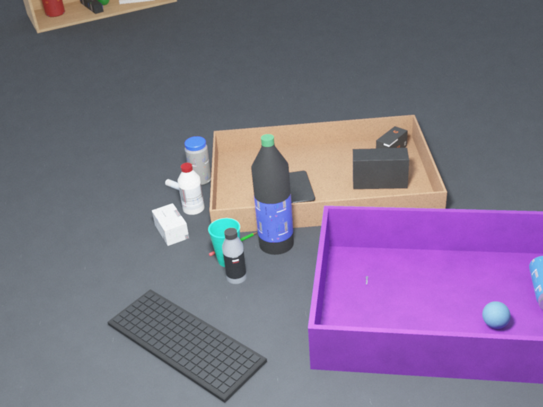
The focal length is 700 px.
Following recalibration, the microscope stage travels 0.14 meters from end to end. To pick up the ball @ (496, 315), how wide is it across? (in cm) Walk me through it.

Depth ≈ 145.6 cm
Edge pixels: (482, 315), (510, 315)
Span in pixels = 510 - 482 = 28 px
Actual span = depth * span in pixels / focal length = 145.6 * 28 / 700 = 5.8 cm
